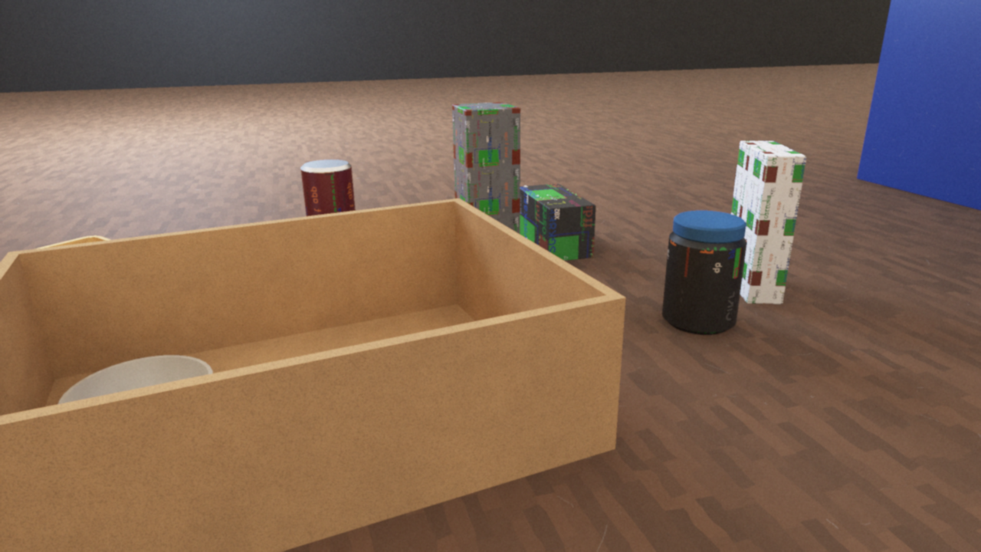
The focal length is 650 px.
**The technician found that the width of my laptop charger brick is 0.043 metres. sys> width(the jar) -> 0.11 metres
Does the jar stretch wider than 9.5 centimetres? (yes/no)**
Yes.

